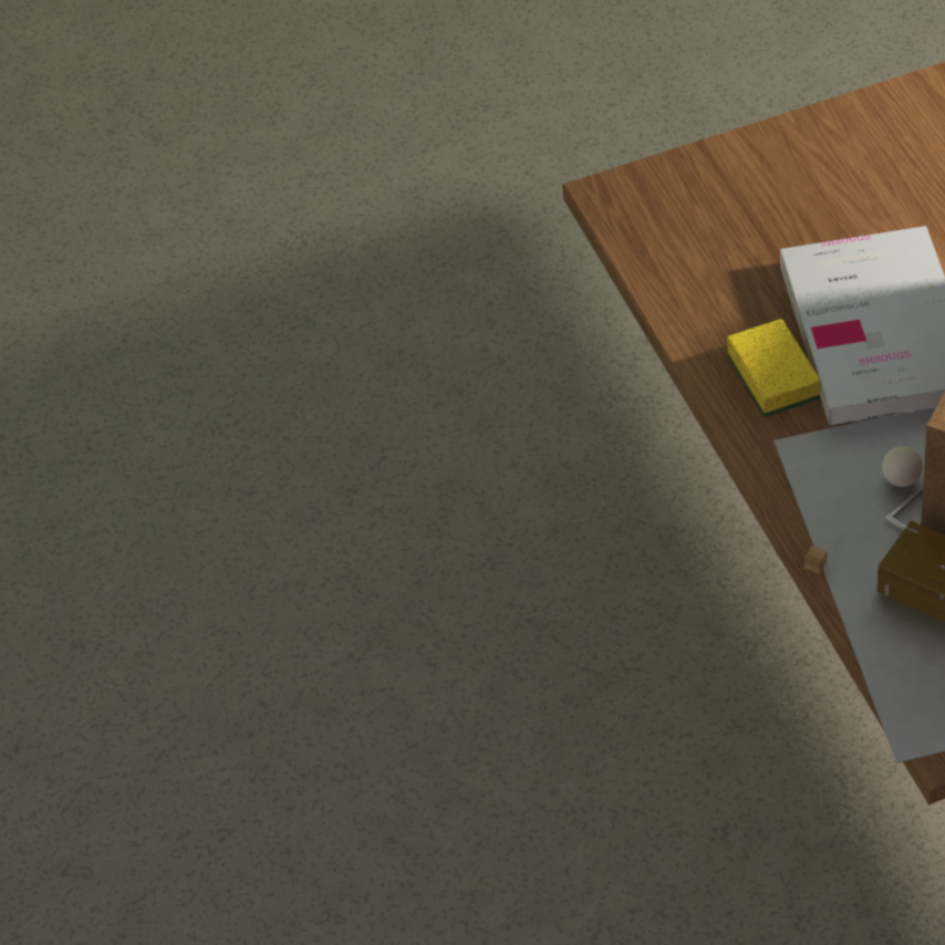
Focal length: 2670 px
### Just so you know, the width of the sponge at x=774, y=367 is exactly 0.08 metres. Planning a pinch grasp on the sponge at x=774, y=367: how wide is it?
0.08 metres

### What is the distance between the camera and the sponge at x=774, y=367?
approx. 3.05 metres

